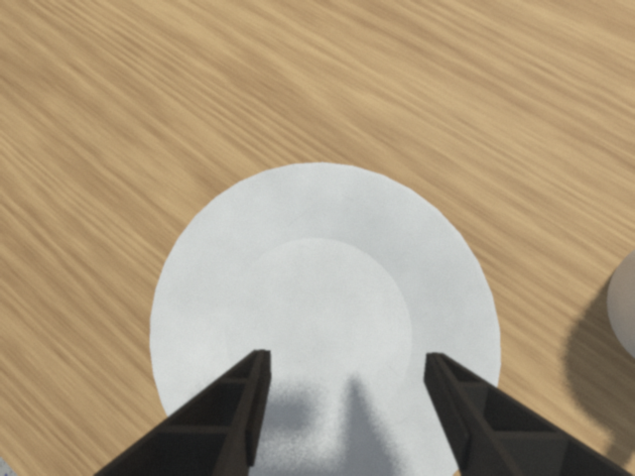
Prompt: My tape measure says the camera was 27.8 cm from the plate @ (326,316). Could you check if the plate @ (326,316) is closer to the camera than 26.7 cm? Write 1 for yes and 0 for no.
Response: 0

